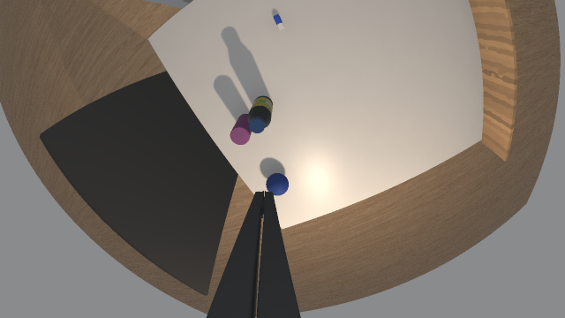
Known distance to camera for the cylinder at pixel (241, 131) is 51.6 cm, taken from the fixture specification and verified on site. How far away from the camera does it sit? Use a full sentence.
The depth of the cylinder at pixel (241, 131) is 51.6 cm.
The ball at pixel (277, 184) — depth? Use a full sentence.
The ball at pixel (277, 184) has a depth from the camera of 65.5 cm.
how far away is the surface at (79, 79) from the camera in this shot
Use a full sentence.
The depth of the surface at (79, 79) is 126.6 cm.
